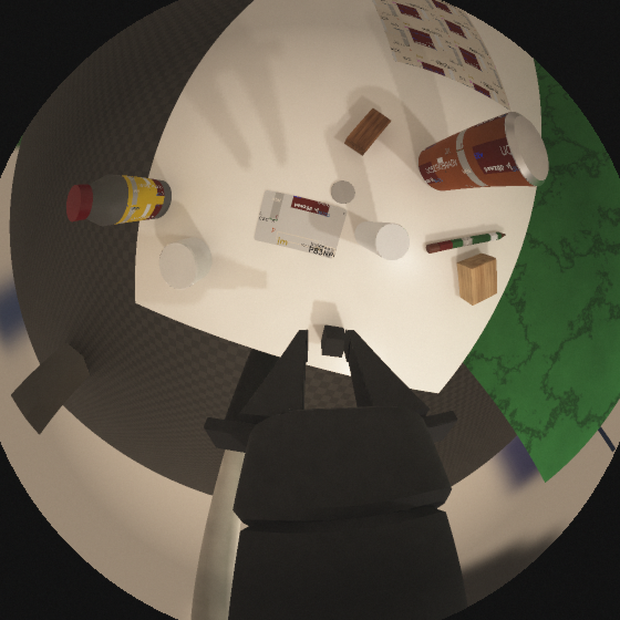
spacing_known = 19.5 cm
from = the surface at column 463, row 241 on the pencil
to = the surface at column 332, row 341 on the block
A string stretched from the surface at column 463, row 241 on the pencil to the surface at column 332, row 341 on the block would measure 19.5 cm.
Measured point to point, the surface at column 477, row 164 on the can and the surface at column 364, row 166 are 11.3 cm apart.
